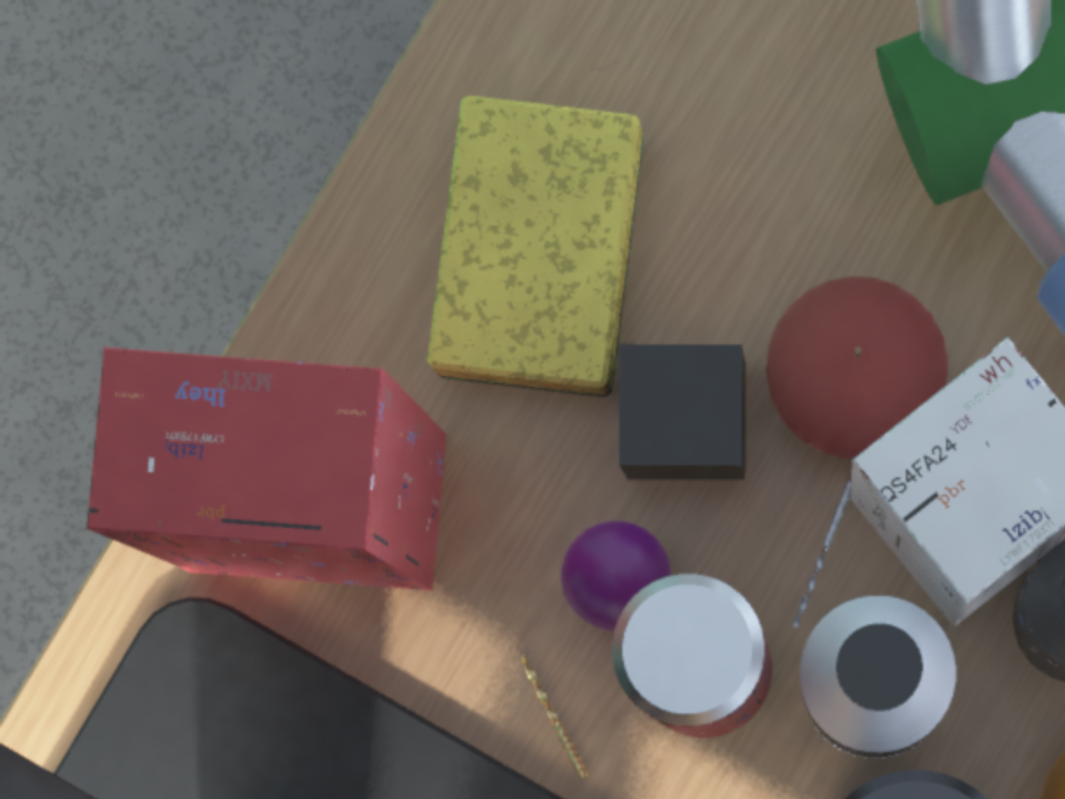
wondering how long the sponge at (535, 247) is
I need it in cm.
11 cm
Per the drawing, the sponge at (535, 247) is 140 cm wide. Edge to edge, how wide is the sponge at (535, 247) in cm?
That 140 cm doesn't fit this picture. I'd estimate 7.2 cm.
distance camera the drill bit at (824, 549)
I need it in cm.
115.8 cm
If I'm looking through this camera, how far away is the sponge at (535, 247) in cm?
114.1 cm
